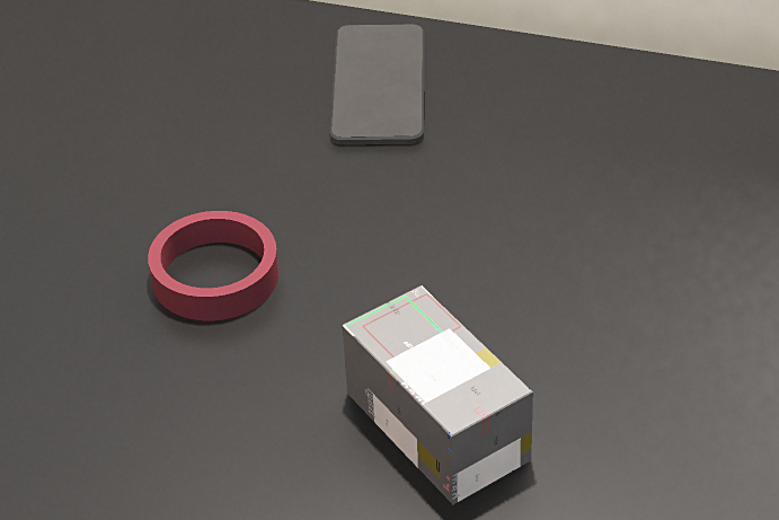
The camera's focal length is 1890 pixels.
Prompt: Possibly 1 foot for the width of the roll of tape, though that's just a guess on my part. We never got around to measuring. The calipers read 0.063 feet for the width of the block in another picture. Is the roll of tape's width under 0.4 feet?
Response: Yep.

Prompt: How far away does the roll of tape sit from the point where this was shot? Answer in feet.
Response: 4.4

